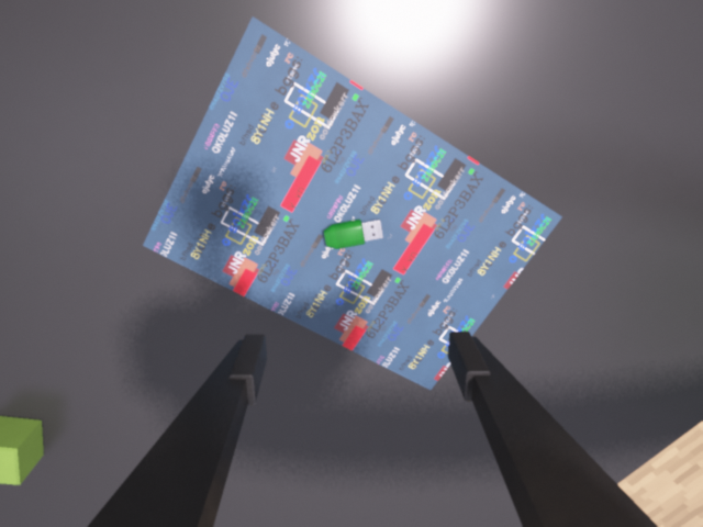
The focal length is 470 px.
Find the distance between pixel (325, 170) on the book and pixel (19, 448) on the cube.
29.5 cm
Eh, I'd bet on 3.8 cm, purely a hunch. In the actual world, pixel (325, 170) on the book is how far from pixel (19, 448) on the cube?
29.5 cm
